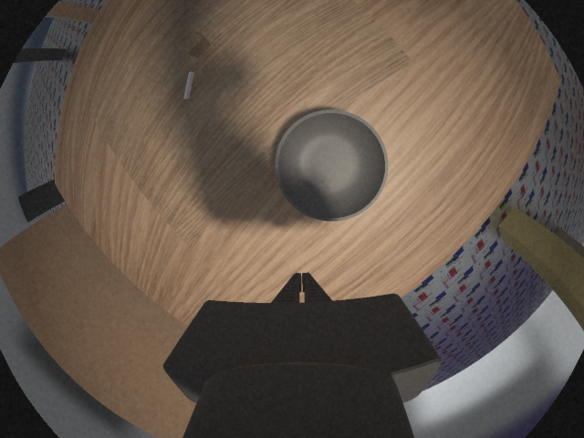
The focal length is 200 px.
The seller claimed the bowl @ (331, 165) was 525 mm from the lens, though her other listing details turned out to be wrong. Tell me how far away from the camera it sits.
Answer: 180 mm.
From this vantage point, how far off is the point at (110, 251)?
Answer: 289 mm.
